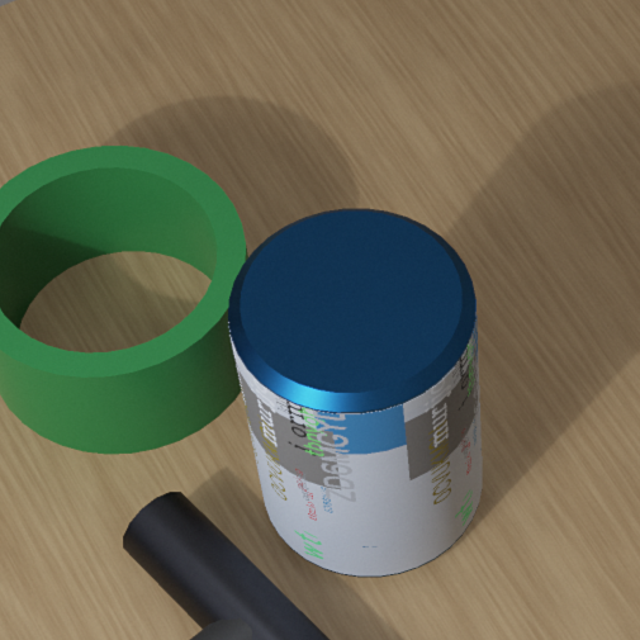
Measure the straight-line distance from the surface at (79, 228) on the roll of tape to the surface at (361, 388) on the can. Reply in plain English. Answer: About 191 mm.
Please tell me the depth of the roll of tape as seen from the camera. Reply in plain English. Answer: 793 mm from the camera.
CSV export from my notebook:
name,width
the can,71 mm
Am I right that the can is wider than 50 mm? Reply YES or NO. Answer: YES
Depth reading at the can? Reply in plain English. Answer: It's 649 mm away.
